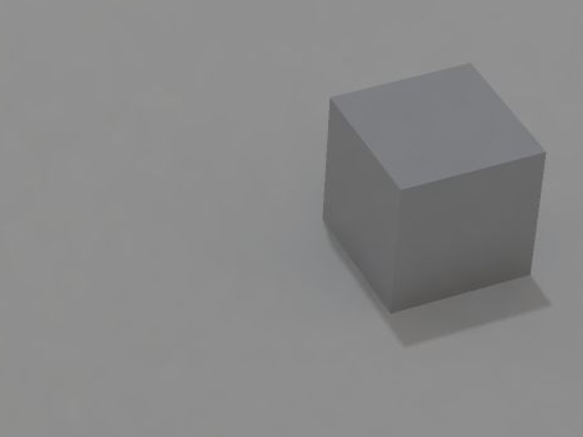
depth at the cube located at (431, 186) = 74.4 cm
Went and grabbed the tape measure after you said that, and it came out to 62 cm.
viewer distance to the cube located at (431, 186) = 62 cm
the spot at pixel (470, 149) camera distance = 62.9 cm
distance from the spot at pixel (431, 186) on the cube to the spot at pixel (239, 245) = 6.4 cm
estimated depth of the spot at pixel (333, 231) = 66.4 cm
